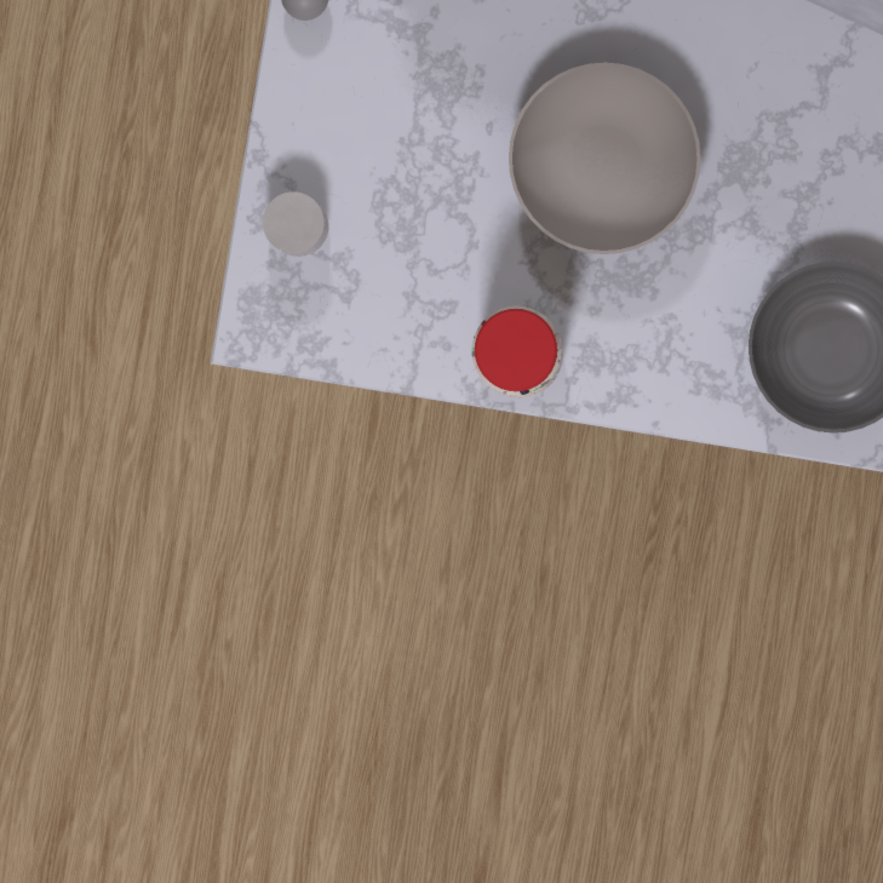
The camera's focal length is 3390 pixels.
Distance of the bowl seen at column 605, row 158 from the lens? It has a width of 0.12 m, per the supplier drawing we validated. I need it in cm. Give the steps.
True size = 12.0 cm (your figure)
Edge pixels: (509, 158), (699, 158)
Size in pixels = 699 - 509 = 190 px
Distance from the camera = focal length * true size / size in pixels = 3390 * 12.0 / 190 = 214.1 cm
